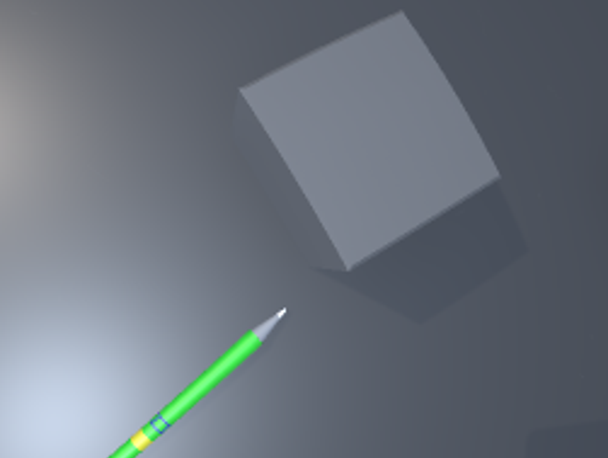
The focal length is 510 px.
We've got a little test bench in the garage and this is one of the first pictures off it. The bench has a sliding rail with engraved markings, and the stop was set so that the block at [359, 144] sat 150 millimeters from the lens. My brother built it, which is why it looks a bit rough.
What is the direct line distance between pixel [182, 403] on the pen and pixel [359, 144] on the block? 121 millimeters
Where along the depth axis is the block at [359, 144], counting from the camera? 150 millimeters
